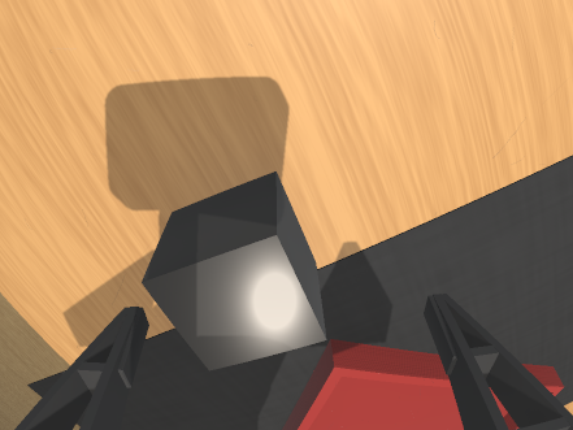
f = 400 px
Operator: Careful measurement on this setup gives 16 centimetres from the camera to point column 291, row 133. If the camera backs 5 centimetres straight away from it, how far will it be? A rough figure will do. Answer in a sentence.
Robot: It works out to 21 centimetres.
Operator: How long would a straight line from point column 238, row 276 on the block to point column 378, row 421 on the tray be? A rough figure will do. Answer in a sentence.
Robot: Going straight from point column 238, row 276 on the block to point column 378, row 421 on the tray covers 20 centimetres.
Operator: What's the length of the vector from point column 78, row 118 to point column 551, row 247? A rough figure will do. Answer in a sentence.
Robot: Measured in 3D, the distance from point column 78, row 118 to point column 551, row 247 is 25 centimetres.
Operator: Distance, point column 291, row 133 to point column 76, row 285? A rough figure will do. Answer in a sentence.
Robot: The distance from point column 291, row 133 to point column 76, row 285 is 14 centimetres.
